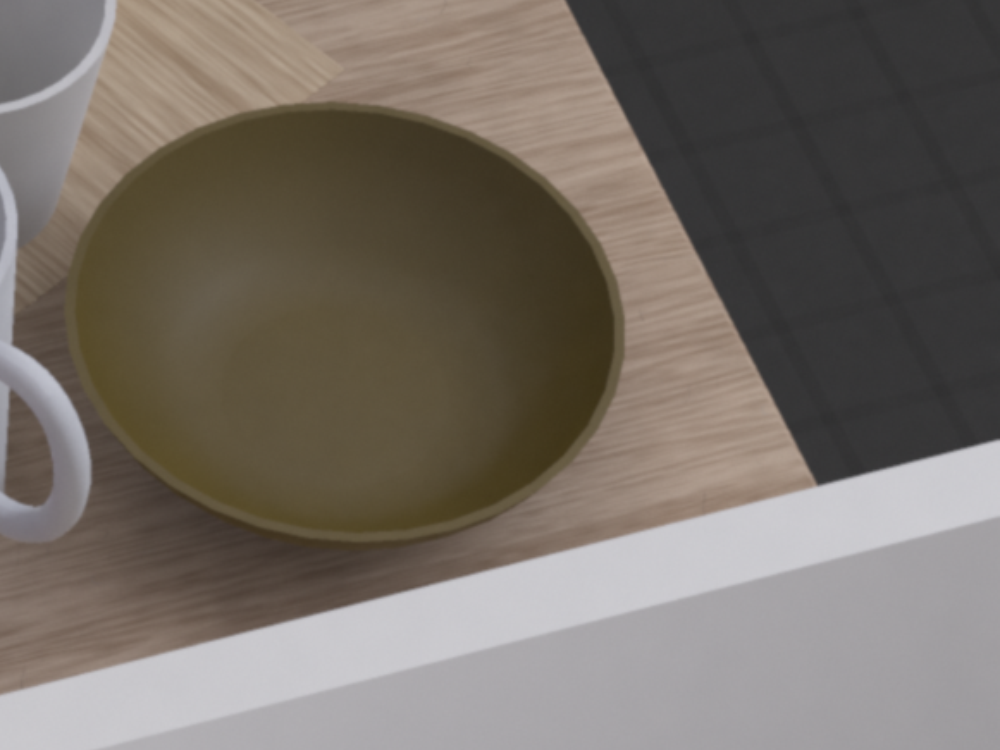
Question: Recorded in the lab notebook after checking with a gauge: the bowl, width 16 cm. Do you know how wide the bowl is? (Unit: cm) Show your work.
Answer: Physical span ≈ 16.0 cm (from the question)
Answer: 16.0 cm
